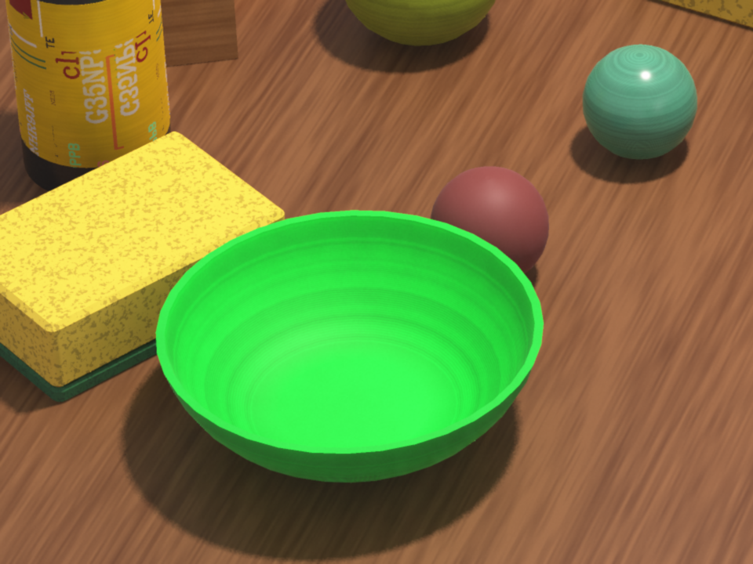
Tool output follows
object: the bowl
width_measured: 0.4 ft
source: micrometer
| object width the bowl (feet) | 0.4 |
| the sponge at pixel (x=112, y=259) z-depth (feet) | 4.7 |
